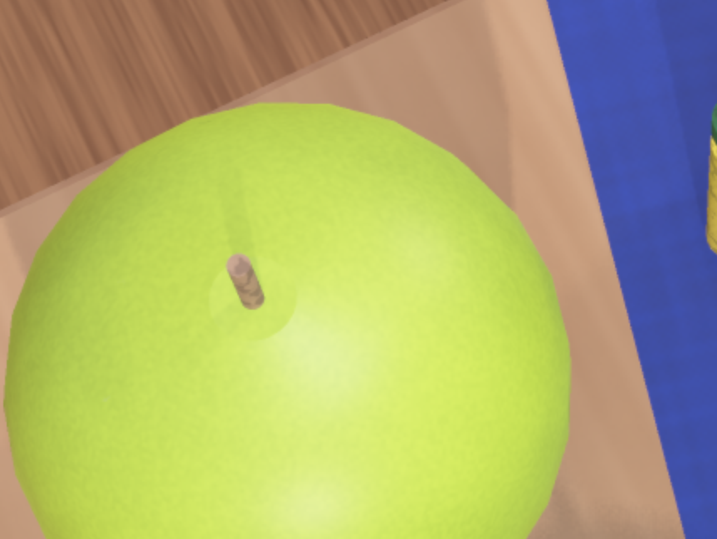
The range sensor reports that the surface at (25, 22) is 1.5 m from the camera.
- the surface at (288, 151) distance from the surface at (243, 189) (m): 0.009
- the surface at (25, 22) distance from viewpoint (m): 1.5
